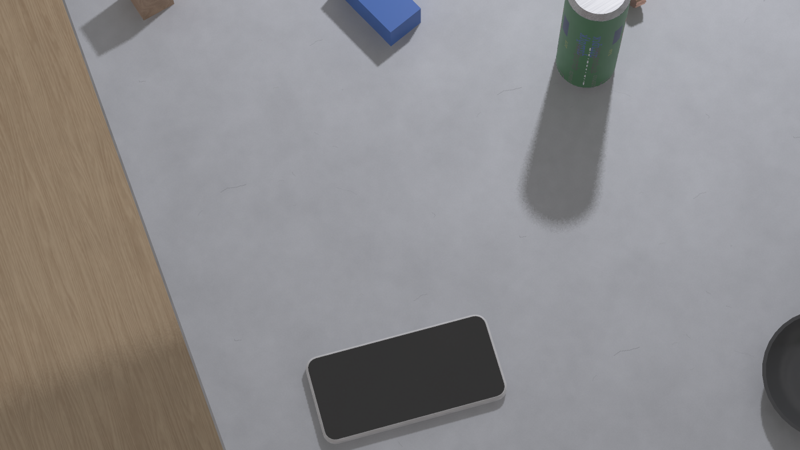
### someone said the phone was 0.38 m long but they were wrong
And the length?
0.16 m

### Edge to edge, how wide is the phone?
0.08 m

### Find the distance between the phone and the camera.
1.54 m

